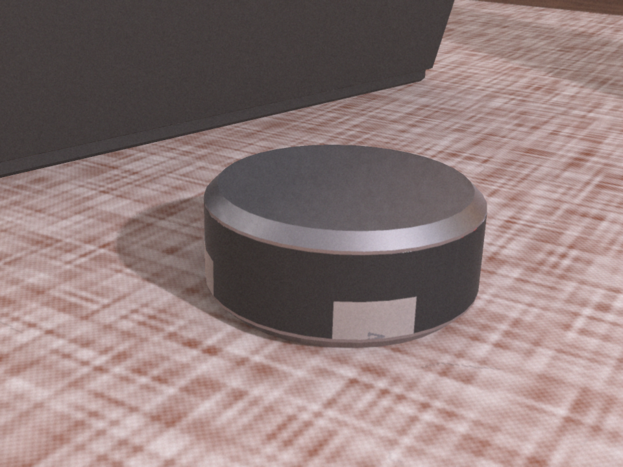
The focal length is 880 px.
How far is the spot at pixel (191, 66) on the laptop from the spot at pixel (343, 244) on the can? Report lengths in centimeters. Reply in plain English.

Straight-line distance, the spot at pixel (191, 66) on the laptop to the spot at pixel (343, 244) on the can: 20.3 cm.

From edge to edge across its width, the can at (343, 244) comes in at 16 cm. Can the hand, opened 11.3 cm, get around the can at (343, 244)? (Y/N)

N

